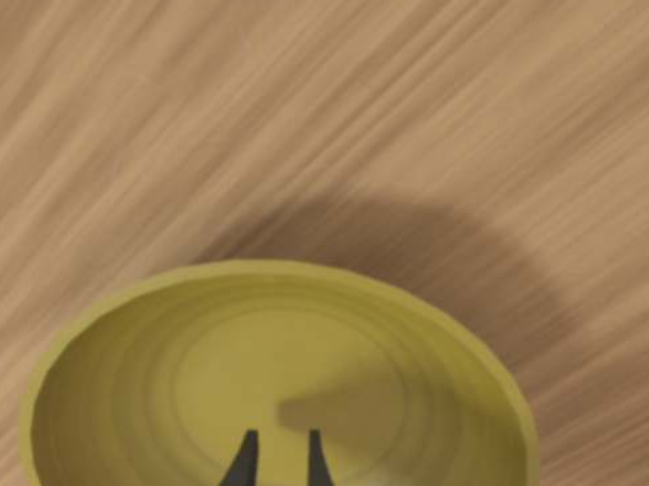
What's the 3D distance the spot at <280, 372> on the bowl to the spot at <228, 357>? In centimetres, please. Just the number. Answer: 1.6
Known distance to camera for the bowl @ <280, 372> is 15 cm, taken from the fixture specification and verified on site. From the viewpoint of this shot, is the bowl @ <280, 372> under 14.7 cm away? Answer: No
